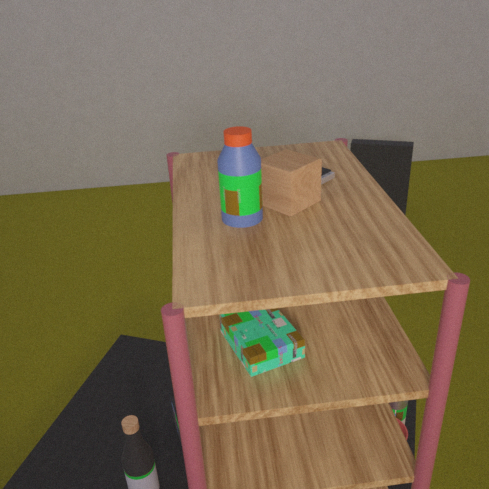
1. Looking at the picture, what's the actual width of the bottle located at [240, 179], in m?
0.05
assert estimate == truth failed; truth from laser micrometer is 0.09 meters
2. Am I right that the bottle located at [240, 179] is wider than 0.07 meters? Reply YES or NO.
YES
